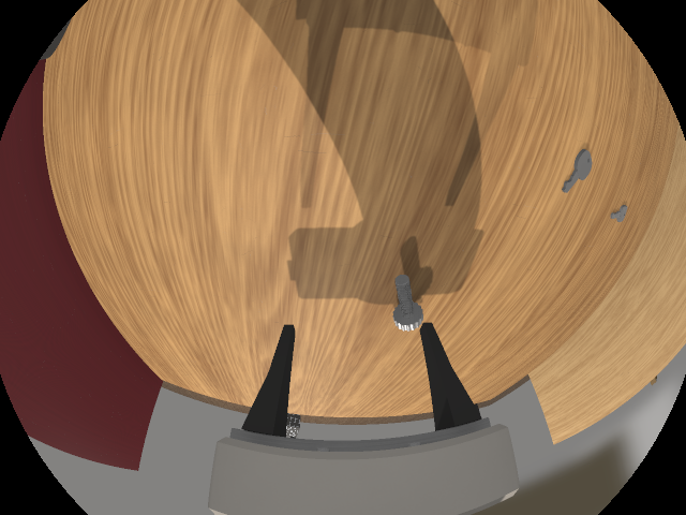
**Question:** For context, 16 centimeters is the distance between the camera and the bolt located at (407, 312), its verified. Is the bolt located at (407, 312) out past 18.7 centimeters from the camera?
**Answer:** Nope.

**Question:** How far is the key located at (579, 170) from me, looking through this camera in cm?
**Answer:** 9.8 centimeters.

